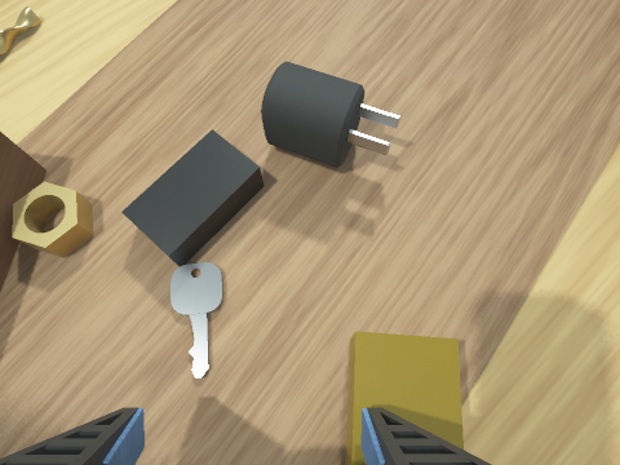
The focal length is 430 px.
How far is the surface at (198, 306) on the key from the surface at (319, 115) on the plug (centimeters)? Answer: 8.6 cm
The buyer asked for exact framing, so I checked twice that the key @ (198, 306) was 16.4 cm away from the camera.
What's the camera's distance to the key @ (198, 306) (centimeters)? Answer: 16.4 cm
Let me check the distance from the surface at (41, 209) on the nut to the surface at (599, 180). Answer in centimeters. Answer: 23.8 cm
